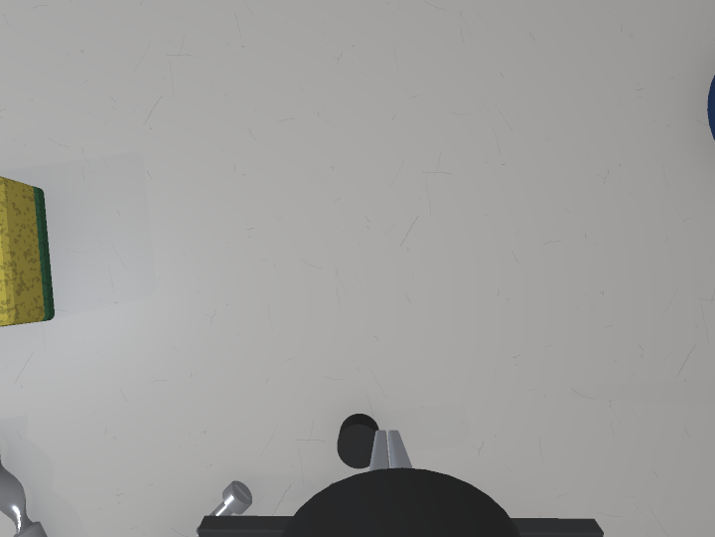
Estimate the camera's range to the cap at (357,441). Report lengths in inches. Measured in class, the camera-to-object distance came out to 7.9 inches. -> 7.9 inches
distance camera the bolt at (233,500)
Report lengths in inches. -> 8 inches
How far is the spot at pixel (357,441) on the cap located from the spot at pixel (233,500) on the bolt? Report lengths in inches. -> 2.7 inches
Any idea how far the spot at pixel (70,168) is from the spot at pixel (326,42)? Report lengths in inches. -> 6.3 inches
